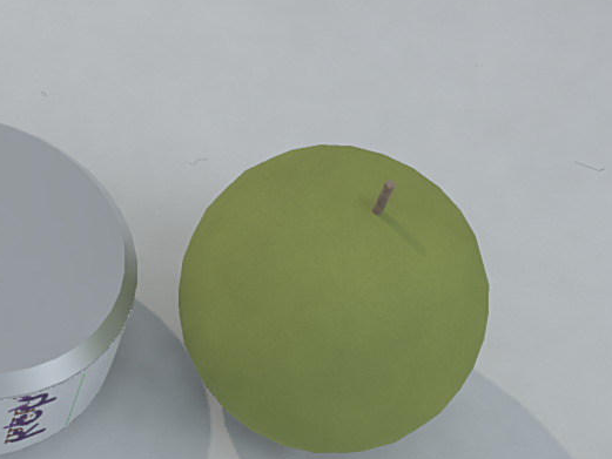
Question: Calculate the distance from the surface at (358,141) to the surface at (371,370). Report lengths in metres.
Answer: Somewhere around 0.133 m.

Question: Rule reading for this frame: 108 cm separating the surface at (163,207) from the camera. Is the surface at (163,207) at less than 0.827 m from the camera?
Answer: No

